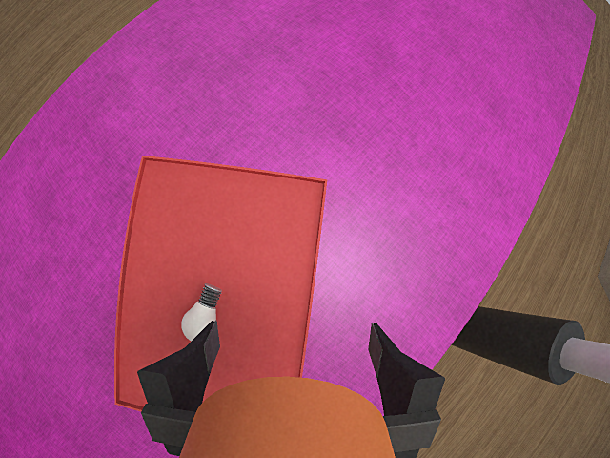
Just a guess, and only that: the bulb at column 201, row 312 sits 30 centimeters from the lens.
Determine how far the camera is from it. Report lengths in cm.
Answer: 24.4 centimeters.
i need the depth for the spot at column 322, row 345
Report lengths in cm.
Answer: 28.1 centimeters.
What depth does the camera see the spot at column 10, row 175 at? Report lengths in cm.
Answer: 25.7 centimeters.
